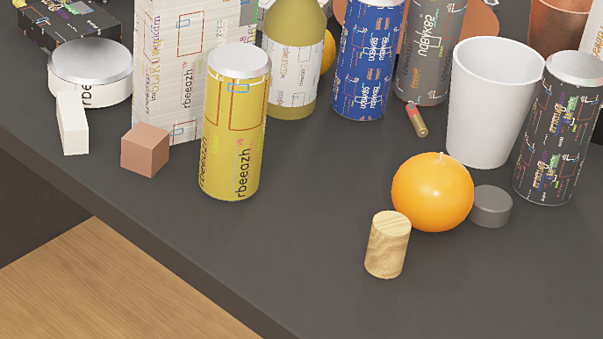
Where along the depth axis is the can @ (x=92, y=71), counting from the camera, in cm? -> 104.4
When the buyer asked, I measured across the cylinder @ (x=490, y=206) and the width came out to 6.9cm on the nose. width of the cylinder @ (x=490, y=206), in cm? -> 6.9
